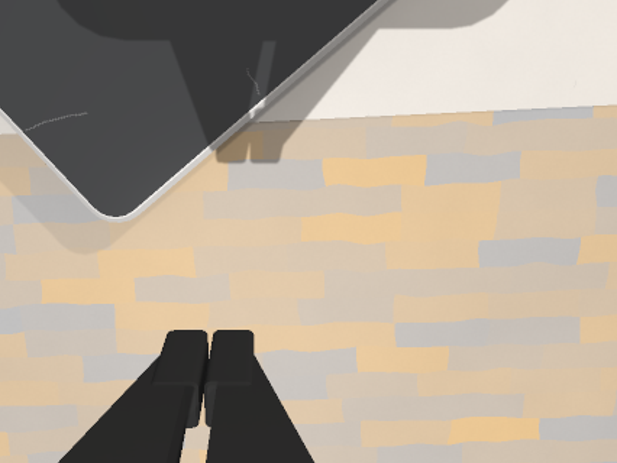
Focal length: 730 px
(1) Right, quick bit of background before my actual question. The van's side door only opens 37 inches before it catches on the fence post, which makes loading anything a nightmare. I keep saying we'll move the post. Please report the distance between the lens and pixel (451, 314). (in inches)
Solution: 9 inches
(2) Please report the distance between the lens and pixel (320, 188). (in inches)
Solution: 8 inches
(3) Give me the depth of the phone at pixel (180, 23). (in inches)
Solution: 7 inches
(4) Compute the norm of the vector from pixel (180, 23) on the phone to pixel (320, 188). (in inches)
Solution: 2 inches
